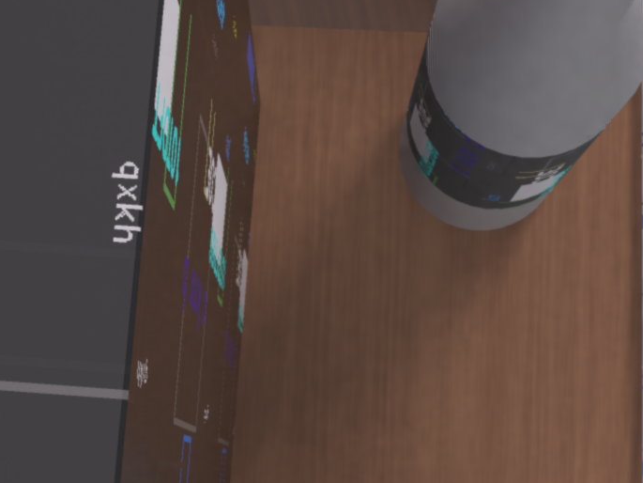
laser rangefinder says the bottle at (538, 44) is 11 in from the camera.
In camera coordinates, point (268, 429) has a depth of 16.1 in.
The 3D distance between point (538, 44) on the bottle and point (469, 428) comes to 6.4 in.
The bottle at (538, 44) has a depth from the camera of 11 in.
